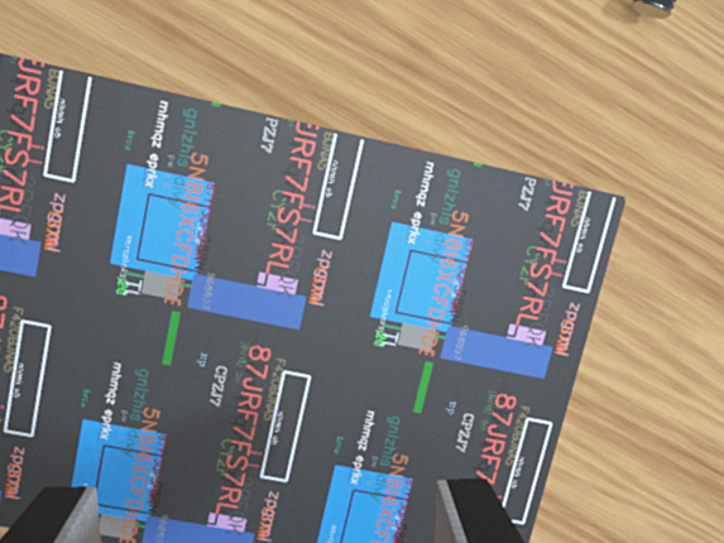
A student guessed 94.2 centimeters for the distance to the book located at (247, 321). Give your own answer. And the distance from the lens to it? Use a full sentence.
The camera sees the book located at (247, 321) at a depth of 20.4 centimeters.
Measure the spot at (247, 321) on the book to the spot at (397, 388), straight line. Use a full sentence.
A straight line from the spot at (247, 321) on the book to the spot at (397, 388) would be 4.8 centimeters long.
